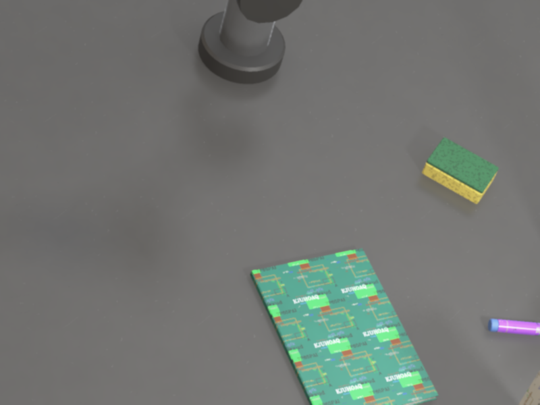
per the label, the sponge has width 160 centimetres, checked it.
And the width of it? About 6 centimetres, going by the photo. Is 160 centimetres a typo?
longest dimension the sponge 9 centimetres
